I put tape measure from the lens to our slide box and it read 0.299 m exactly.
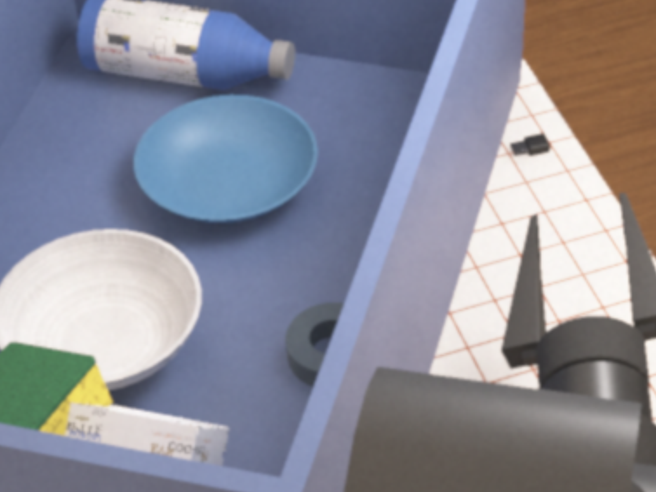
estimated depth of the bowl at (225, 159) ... 1.287 m
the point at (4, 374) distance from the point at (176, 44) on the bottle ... 0.388 m
